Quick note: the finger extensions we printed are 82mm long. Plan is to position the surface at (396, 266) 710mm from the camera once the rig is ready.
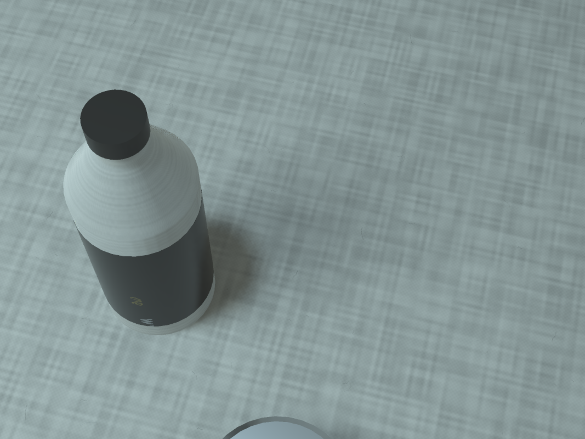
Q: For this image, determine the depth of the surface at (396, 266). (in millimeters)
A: Around 596mm.
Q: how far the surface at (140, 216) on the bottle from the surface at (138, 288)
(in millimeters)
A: Around 71mm.
